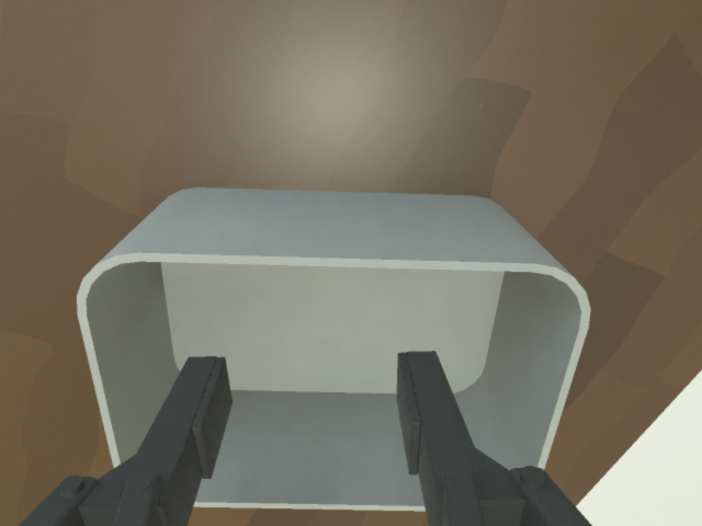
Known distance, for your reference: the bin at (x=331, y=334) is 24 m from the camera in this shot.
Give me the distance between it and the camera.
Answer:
It looks closer to 23.8 cm, so I'd double-check that 24 m.
